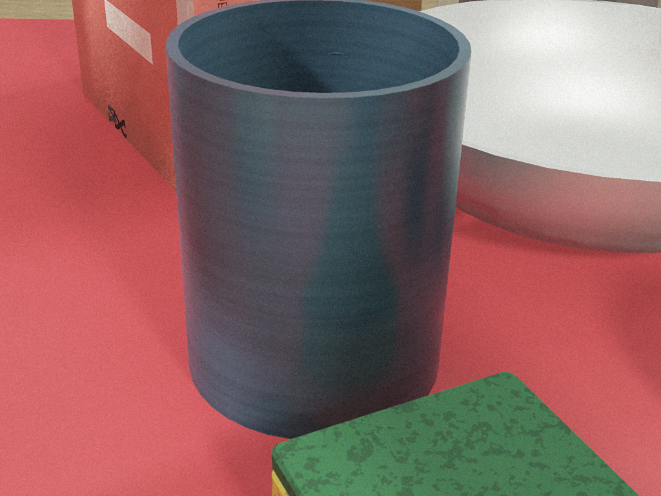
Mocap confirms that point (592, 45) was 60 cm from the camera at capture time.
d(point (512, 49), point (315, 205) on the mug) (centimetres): 34.8
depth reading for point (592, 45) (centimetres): 60
